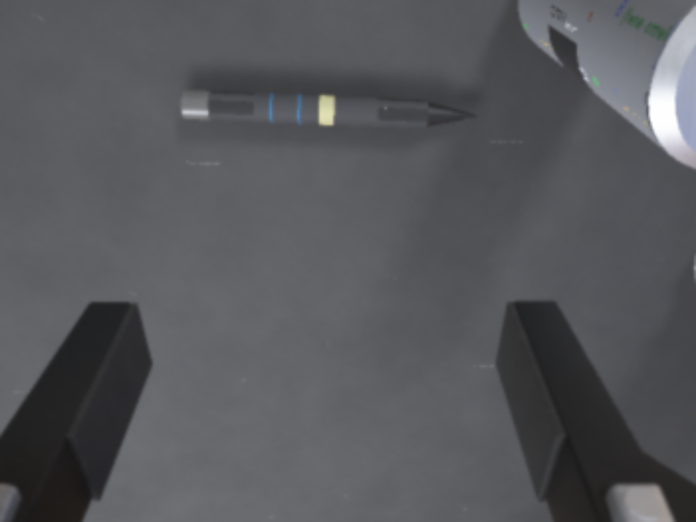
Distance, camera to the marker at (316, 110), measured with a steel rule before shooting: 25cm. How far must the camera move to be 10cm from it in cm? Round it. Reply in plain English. That would be 15cm.
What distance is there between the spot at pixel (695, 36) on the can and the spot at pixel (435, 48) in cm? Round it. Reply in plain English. Straight line: 13cm.
